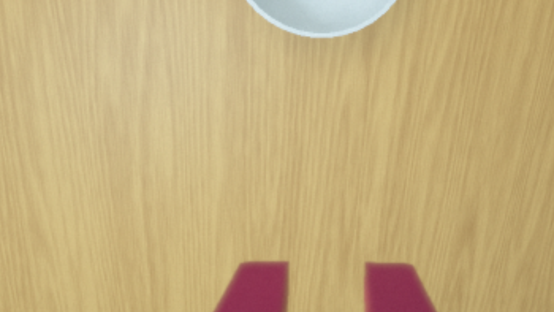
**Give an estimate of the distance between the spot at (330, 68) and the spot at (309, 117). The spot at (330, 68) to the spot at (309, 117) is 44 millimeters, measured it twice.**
Straight line: 44 millimeters.

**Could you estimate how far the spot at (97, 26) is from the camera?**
That's 405 millimeters.

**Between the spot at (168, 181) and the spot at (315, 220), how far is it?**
It comes to 128 millimeters.

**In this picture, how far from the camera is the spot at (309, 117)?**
The depth is 421 millimeters.

